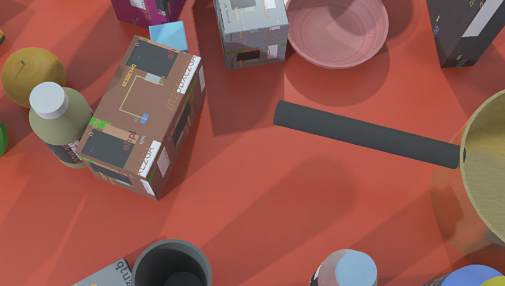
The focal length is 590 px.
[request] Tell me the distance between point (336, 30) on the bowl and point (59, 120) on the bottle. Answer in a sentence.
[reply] Point (336, 30) on the bowl and point (59, 120) on the bottle are 32.1 cm apart.
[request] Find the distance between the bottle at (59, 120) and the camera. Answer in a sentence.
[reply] The scene depth at the bottle at (59, 120) is 52.3 cm.
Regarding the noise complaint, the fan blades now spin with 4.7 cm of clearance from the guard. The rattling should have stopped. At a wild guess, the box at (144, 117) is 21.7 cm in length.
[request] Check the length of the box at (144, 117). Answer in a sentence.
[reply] The overall length of the box at (144, 117) works out to 14.7 cm.
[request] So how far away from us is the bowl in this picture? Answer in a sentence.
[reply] The camera is separated from the bowl by 66.8 cm.
